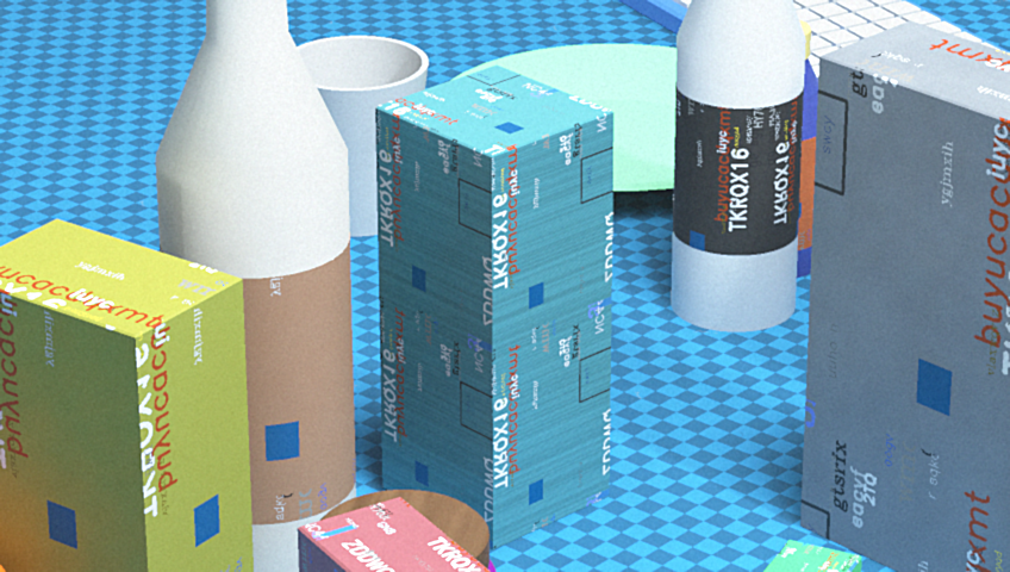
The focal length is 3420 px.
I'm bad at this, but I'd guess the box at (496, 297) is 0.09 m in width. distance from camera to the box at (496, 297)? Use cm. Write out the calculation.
Real size ≈ 9.8 cm
Edges: (379, 307), (611, 307)
Size in pixels = 611 - 379 = 232 px
Distance from the camera = focal length × real size / size in pixels = 3420 × 9.8 / 232 = 144.5 cm
